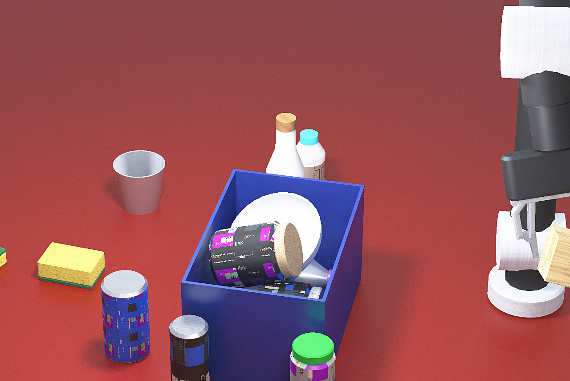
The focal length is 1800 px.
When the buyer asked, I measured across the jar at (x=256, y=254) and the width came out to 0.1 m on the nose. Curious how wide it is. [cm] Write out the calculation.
Physical size = 10.0 cm (given)
No estimate is needed, so the answer is 10.0 cm.
